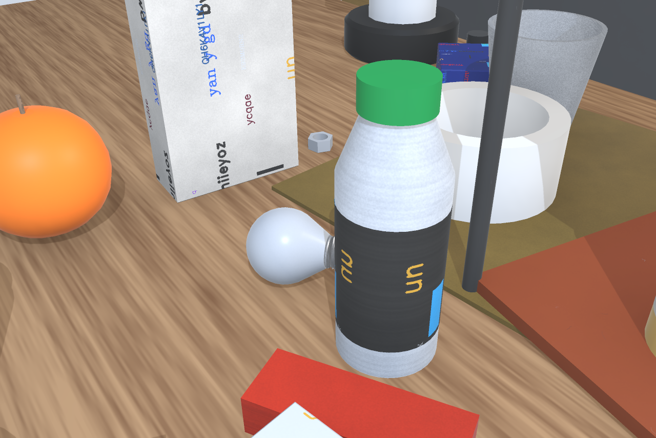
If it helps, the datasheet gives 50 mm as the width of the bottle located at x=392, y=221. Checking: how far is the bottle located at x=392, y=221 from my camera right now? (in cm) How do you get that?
Physical span ≈ 5.0 cm (your figure)
Endpoints: (334, 218), (450, 218)
Apparent span = 450 − 334 = 116 px
Focal length ≈ 630 px
Distance = focal length × physical span ÷ apparent span = 630 × 5.0 ÷ 116 = 27.2 cm
